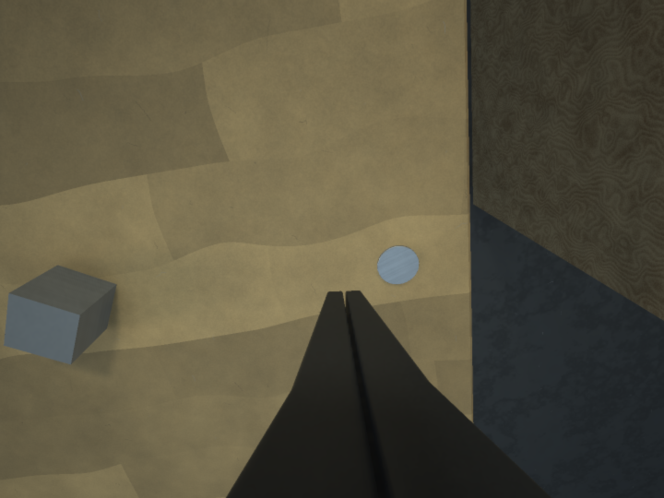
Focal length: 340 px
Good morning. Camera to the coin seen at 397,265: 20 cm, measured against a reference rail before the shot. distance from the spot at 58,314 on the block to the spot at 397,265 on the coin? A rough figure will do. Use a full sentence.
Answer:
The vector from the spot at 58,314 on the block to the spot at 397,265 on the coin has a length of 18 cm.
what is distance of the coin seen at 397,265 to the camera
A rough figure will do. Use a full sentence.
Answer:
The distance from the camera to the coin seen at 397,265 is 20 cm.
